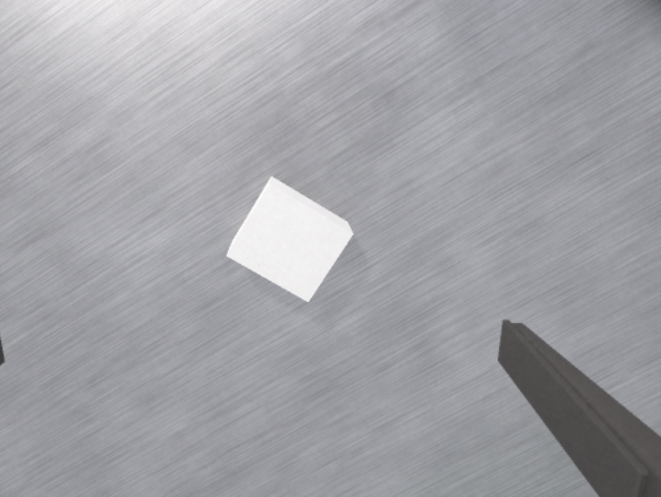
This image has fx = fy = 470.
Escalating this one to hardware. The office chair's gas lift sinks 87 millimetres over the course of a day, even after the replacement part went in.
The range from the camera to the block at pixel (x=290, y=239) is 217 millimetres.
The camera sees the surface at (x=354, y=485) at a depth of 288 millimetres.
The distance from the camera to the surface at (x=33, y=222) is 226 millimetres.
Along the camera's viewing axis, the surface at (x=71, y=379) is 253 millimetres out.
